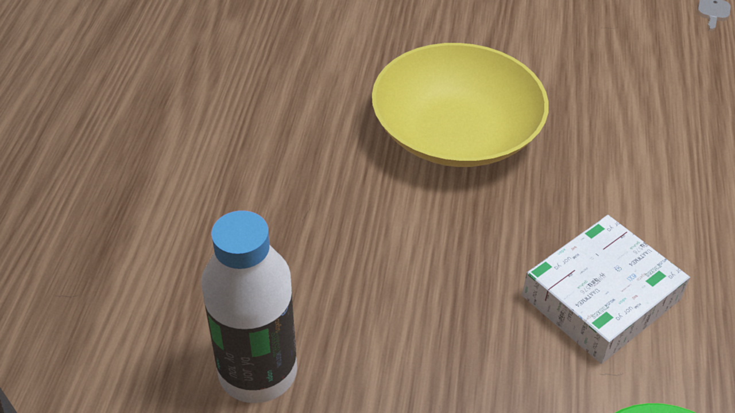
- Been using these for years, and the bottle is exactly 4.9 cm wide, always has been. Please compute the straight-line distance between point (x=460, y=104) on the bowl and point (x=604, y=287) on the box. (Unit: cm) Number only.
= 21.9
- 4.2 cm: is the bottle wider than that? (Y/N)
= Y.
